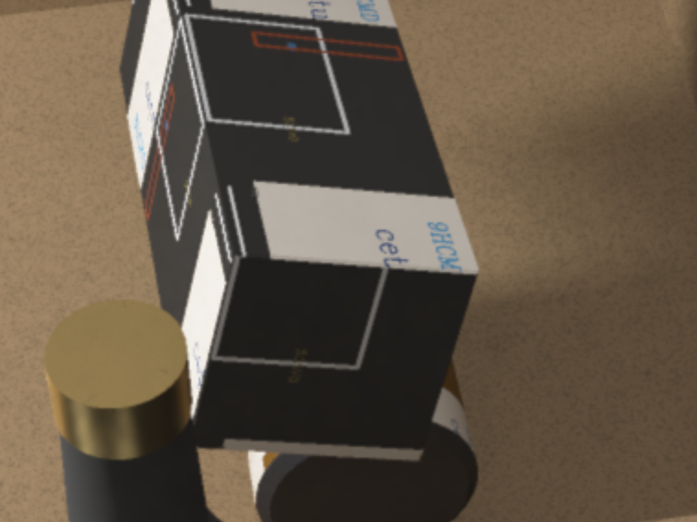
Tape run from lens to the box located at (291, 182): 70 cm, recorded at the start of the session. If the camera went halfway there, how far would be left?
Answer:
35 cm
